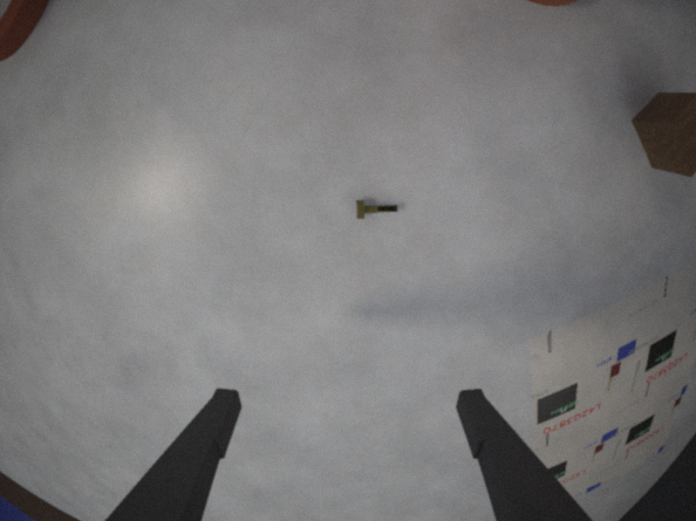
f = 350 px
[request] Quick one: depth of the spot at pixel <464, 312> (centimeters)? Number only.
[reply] 20
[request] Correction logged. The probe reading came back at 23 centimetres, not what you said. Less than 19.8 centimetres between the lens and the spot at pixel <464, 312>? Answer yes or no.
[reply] no
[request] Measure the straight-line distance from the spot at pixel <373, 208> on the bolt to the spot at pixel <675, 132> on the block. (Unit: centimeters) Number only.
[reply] 20.8
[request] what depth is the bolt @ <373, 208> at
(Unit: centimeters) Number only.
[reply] 19.9
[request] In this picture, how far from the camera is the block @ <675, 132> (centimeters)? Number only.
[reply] 13.9
